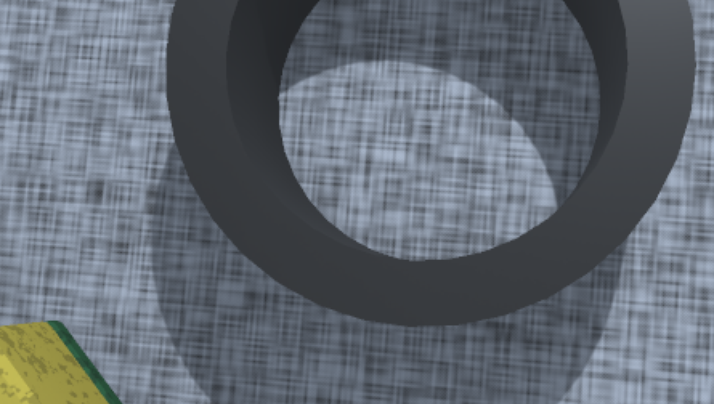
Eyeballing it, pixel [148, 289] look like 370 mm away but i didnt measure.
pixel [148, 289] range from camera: 242 mm
